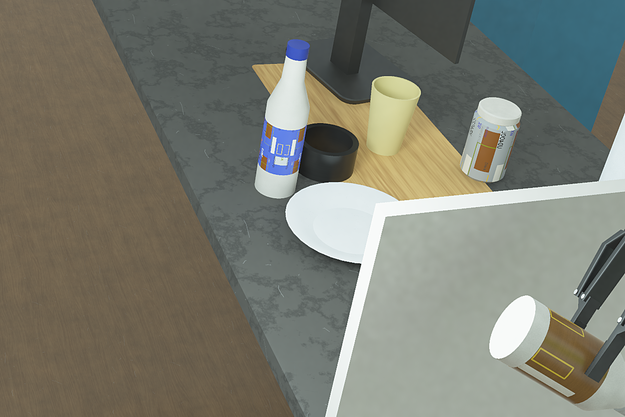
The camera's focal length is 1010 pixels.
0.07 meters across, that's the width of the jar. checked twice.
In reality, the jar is 0.07 meters wide.
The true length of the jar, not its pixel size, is 0.13 meters.
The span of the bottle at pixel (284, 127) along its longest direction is 0.24 meters.
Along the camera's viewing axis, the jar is 1.54 meters out.
